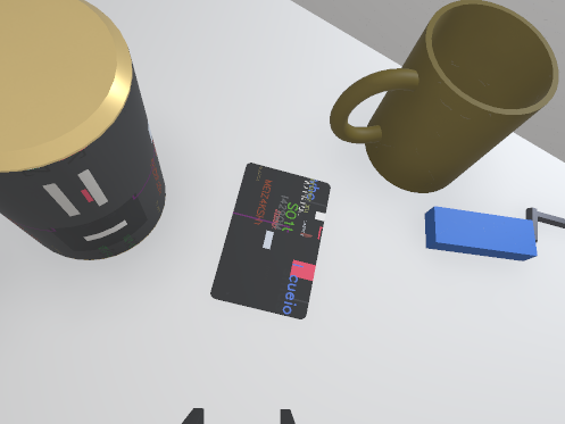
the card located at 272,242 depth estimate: 23.9cm
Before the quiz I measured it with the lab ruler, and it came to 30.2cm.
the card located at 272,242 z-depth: 30.2cm
